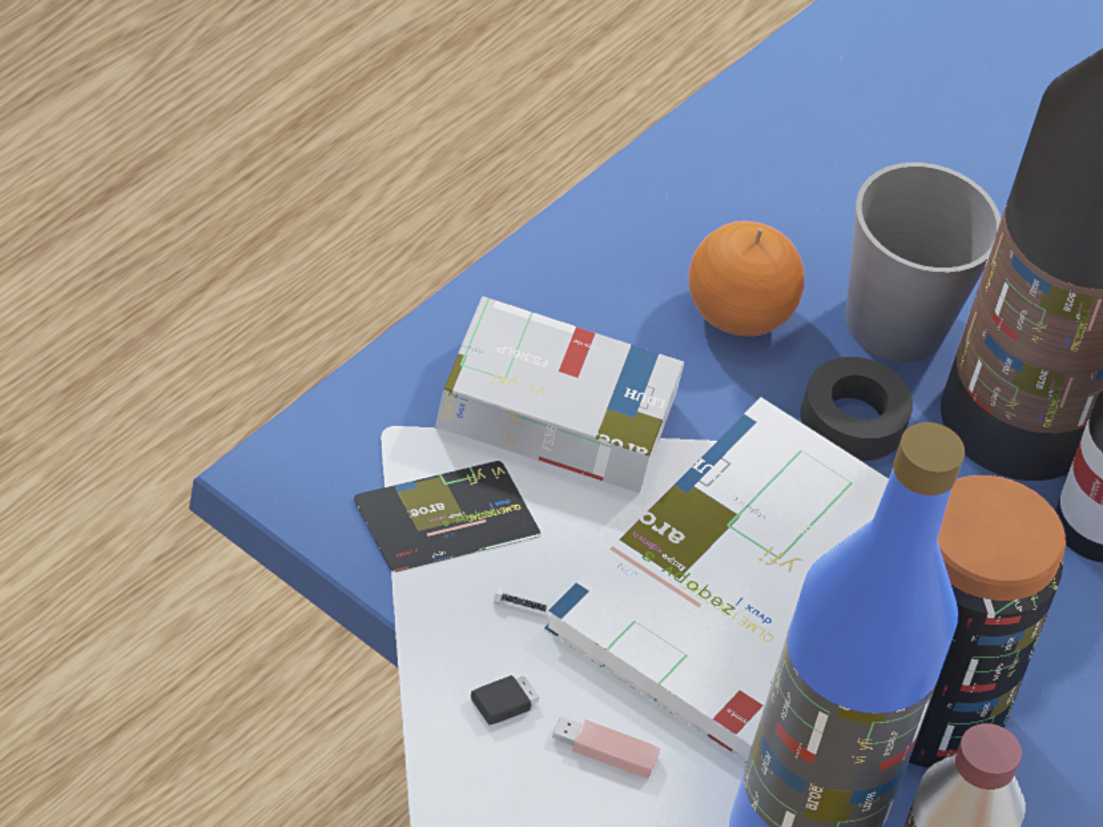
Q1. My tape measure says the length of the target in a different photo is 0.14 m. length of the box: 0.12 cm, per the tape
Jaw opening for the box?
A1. About 0.08 m.

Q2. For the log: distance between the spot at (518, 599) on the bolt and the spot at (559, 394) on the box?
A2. Estimated: 0.13 m.

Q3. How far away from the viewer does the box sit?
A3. Around 2.56 m.

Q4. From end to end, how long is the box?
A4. I think there's been a mix-up: it looks like 0.12 m, not 0.12 cm.

